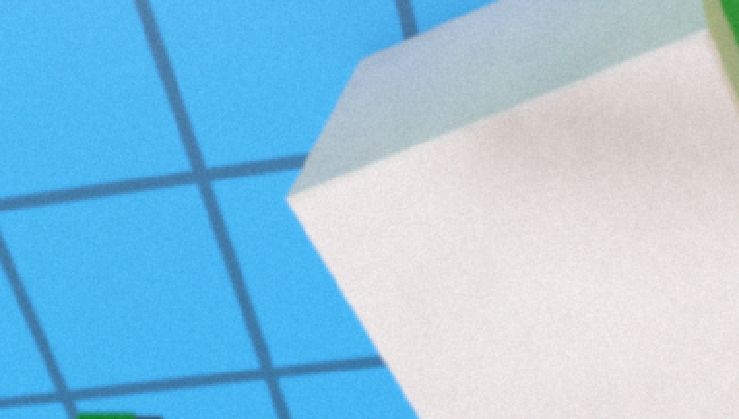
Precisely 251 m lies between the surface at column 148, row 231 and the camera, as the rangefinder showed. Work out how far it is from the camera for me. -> It looks closer to 251mm, so I'd double-check that 251 m.
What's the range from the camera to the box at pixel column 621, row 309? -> 171mm
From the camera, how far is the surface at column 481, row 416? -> 186mm
